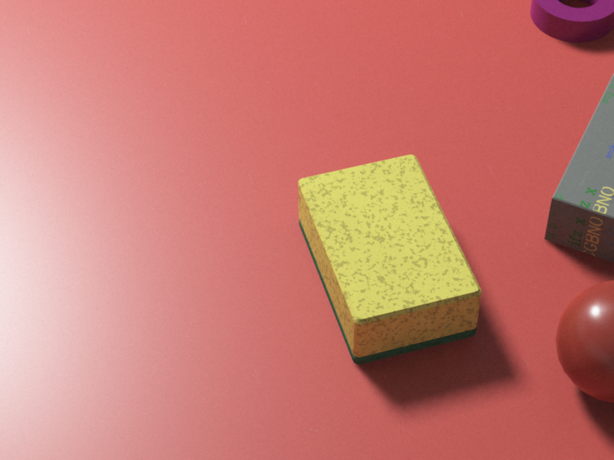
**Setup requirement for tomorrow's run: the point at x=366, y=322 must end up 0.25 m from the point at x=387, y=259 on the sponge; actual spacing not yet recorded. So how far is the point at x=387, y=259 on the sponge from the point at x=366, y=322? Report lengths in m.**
0.045 m

